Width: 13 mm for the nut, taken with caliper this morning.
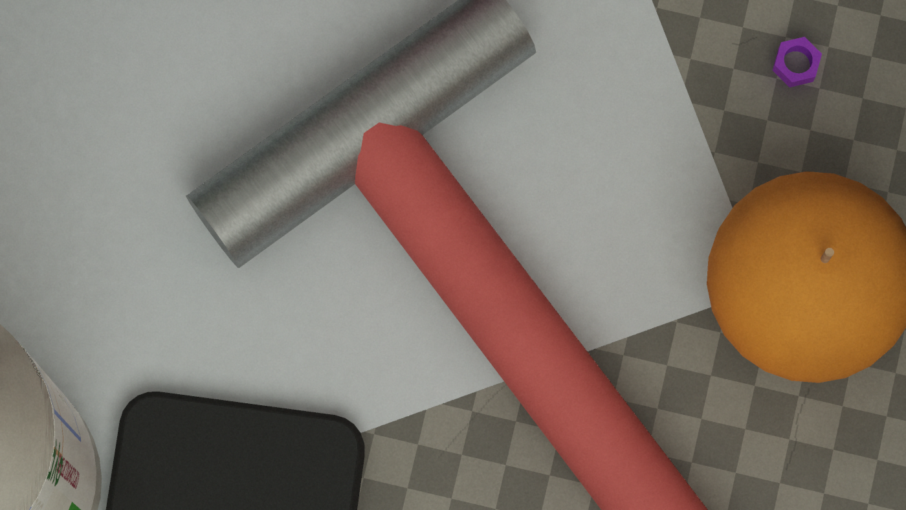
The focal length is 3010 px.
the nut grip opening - 13 mm.
